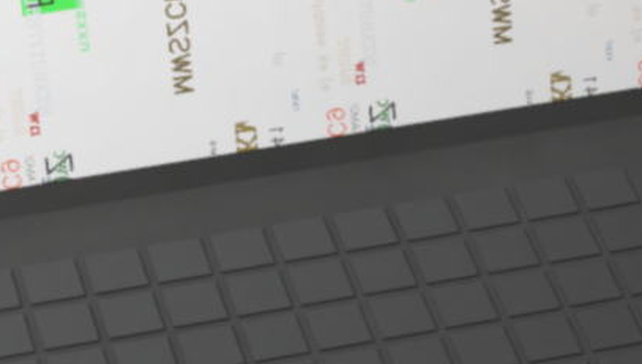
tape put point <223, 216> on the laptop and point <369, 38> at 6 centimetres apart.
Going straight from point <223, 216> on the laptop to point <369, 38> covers 6 centimetres.
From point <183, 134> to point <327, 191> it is 4 centimetres.
